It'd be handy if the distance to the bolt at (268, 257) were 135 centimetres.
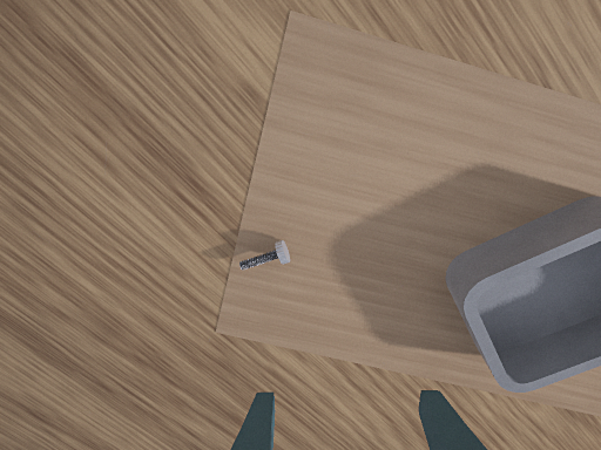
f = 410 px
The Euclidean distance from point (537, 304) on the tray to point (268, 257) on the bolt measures 18 centimetres.
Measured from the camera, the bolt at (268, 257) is 25 centimetres away.
